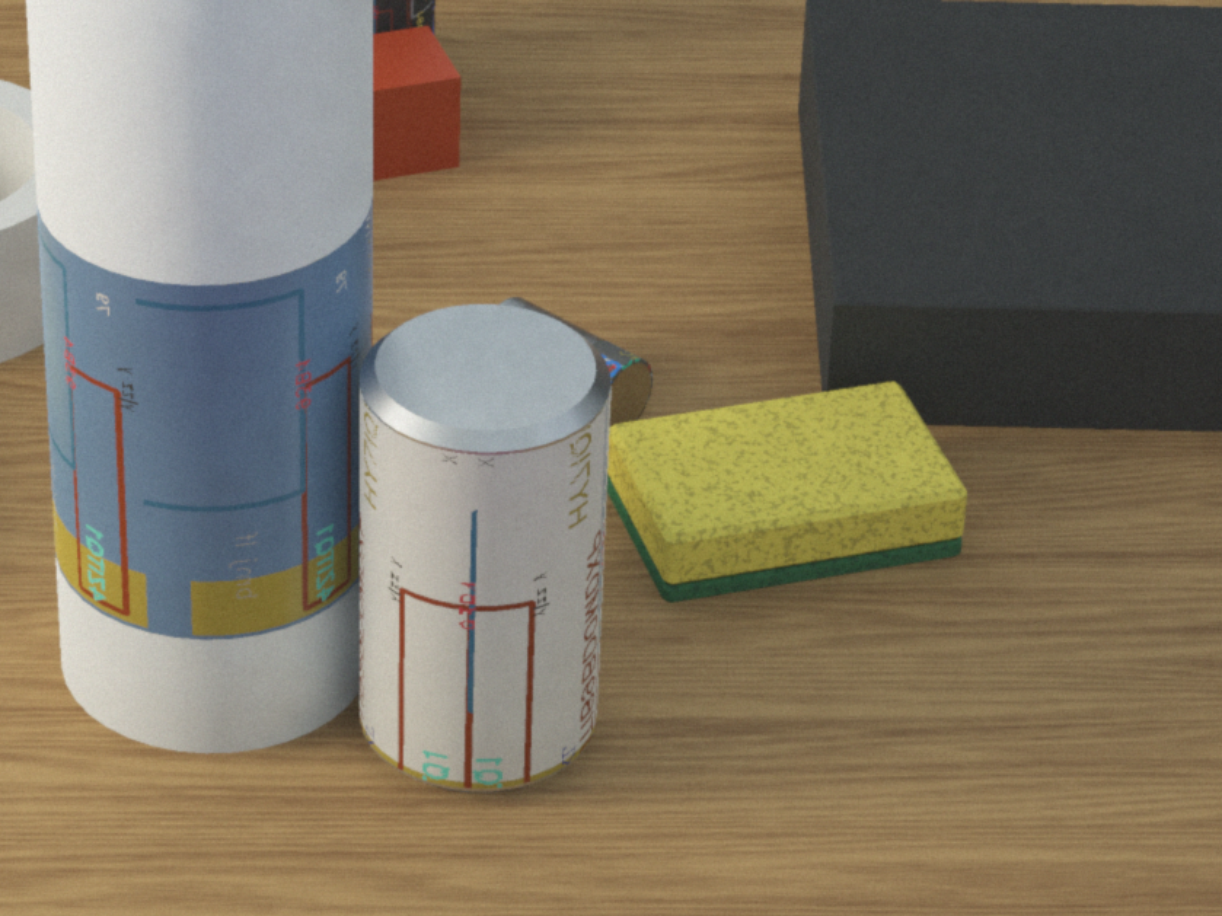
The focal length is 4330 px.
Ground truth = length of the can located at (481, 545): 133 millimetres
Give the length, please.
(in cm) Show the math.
Physical size = 13.3 cm (given)
So the length is 13.3 cm.
